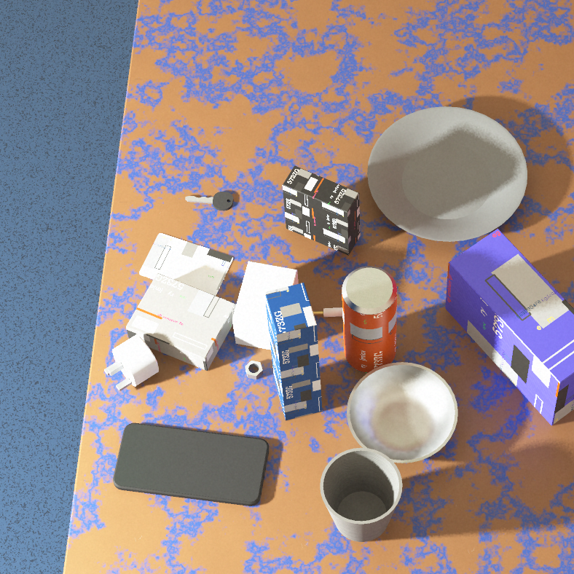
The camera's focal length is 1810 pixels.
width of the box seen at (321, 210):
0.09 metres
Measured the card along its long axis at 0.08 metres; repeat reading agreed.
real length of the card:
0.08 metres
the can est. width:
0.05 metres
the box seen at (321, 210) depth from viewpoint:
1.74 metres
